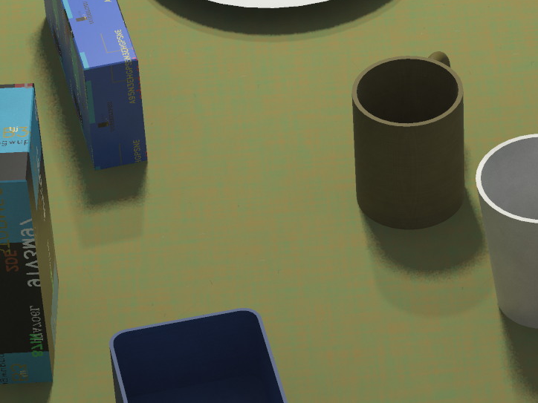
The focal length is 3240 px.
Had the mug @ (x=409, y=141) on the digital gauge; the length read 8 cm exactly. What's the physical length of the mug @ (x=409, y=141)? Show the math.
Real size = 8.0 cm (as stated)
Answer: 8.0 cm
